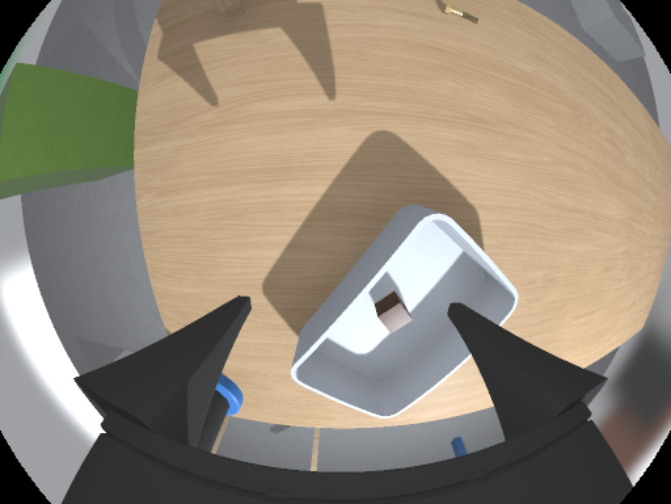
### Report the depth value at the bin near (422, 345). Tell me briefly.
It's roughly 235 mm from the lens.

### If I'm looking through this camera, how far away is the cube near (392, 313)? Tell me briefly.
About 196 mm from the camera.

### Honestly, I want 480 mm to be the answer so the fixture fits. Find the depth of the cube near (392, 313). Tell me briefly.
Maybe 196 mm.

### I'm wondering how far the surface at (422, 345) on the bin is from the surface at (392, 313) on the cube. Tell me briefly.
79 mm

